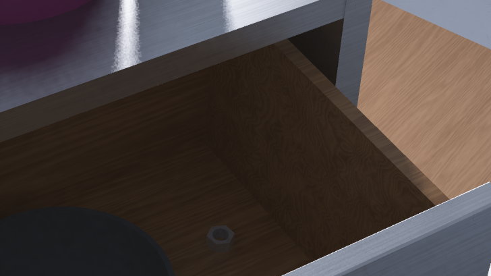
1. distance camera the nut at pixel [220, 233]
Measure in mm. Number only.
751
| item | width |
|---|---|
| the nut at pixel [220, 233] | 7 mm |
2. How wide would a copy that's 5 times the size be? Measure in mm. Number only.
35
